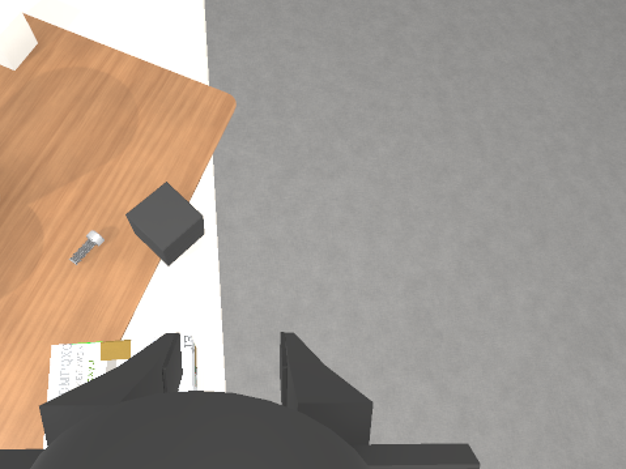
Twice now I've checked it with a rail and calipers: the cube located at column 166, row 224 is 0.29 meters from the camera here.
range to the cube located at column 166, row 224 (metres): 0.29
